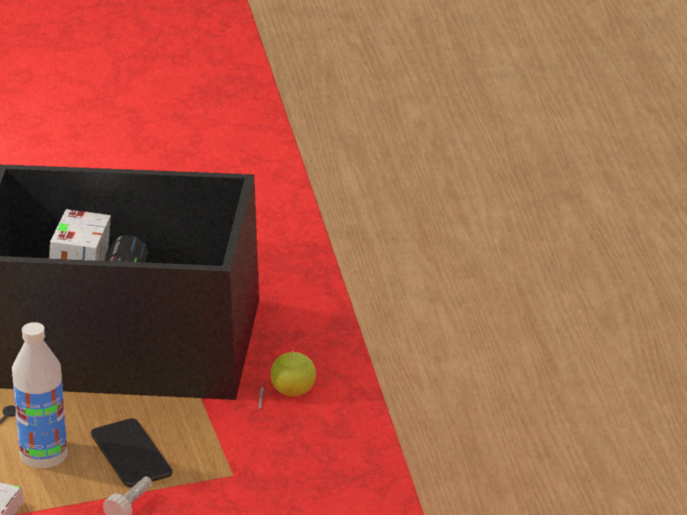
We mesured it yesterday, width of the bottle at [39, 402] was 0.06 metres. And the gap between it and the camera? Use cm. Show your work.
Actual size ≈ 6.0 cm (as stated)
Edges: (15, 397), (62, 393)
Size in the image = √((62 − 15)² + (397 − 393)²) = 47 px
Focal length ≈ 3410 px
Depth = focal length × actual size / size in the image = 3410 × 6.0 / 47 = 435.3 cm
